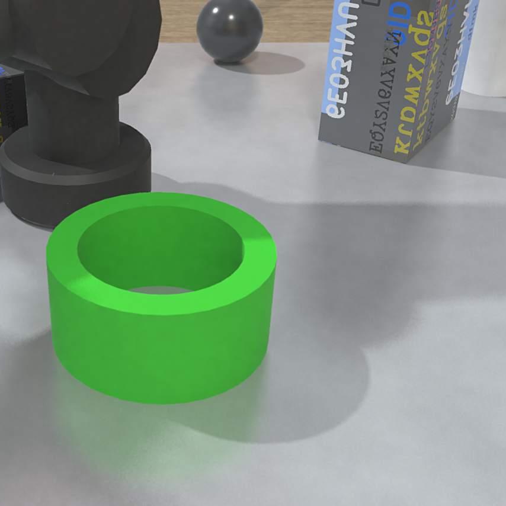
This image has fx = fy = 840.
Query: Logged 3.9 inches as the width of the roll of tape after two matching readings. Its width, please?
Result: 3.9 inches
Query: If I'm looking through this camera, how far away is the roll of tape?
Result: 13.5 inches
